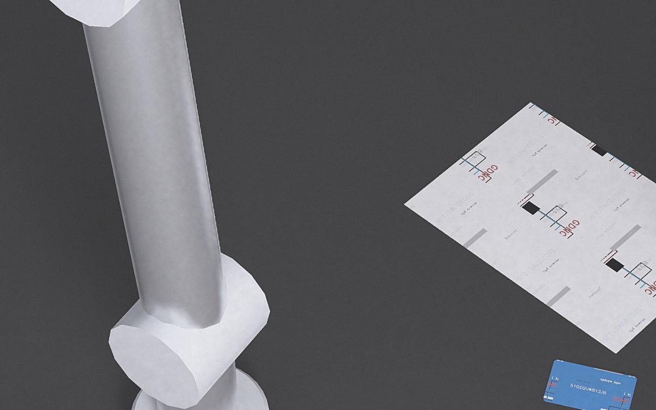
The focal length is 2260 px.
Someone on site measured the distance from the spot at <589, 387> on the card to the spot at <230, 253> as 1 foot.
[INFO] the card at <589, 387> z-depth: 5.6 feet
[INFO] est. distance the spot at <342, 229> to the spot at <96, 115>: 0.8 feet
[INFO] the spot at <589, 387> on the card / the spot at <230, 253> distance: 1 foot
